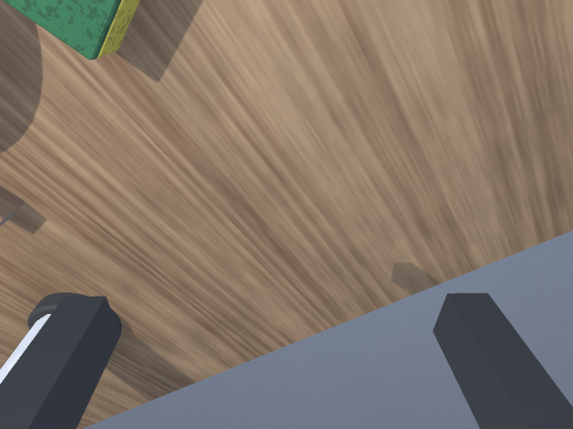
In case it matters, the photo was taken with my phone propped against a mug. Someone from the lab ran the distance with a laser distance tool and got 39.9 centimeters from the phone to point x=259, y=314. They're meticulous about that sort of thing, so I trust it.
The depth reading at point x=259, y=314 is 39.9 centimeters.
